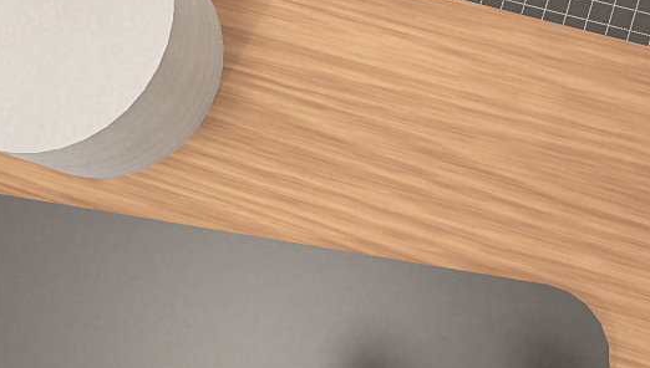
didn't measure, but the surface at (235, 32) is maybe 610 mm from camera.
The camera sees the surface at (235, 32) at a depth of 176 mm.
